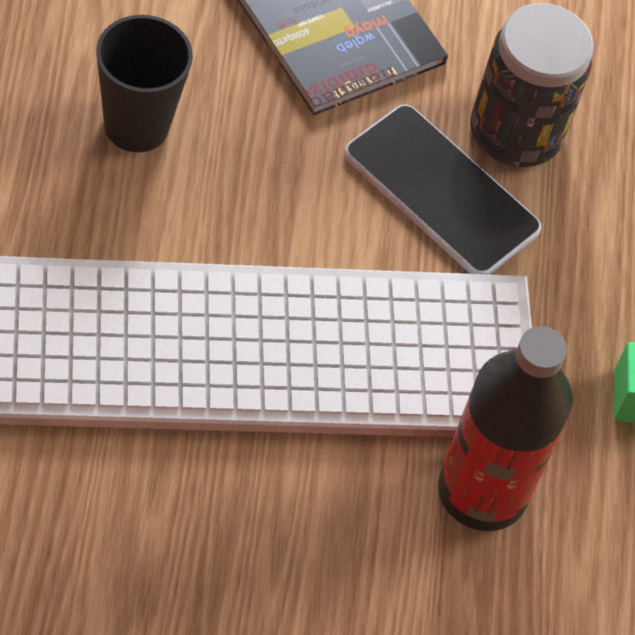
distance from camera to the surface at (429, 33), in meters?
Roughly 1.82 m.
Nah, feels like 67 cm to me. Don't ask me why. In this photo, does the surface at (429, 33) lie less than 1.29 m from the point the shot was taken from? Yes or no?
No.
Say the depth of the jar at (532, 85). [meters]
Roughly 1.69 m.
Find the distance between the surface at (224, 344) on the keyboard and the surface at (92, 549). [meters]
Roughly 0.18 m.
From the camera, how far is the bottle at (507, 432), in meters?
Roughly 1.5 m.
